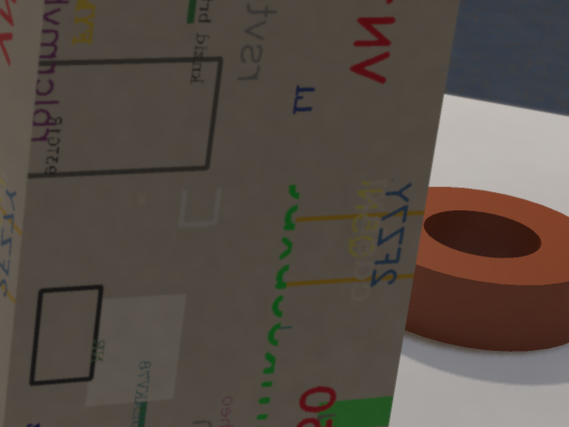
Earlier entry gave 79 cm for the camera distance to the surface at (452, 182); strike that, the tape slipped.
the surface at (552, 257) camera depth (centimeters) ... 63.2
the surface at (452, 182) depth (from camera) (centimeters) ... 72.8
